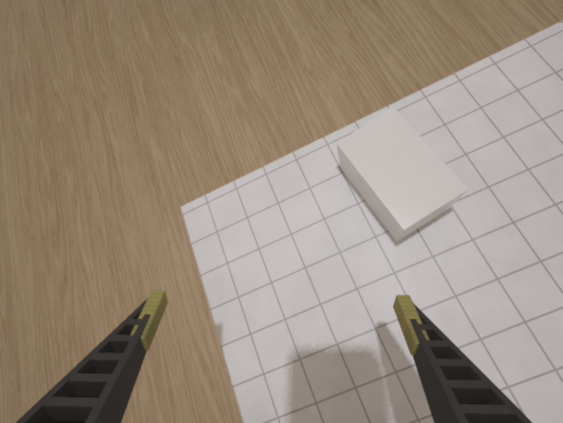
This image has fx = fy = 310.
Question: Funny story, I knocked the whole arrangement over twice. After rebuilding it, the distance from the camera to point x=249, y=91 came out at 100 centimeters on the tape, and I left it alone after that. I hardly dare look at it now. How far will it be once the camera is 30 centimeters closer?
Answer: 70 centimeters

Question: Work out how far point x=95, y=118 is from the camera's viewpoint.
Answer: around 113.2 centimeters

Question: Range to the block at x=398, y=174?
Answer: around 18.5 centimeters

